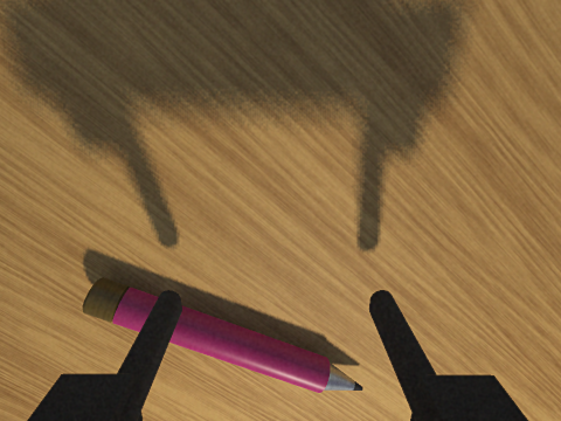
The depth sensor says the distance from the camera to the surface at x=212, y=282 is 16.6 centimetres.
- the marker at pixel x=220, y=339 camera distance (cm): 16.1
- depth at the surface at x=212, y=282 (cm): 16.6
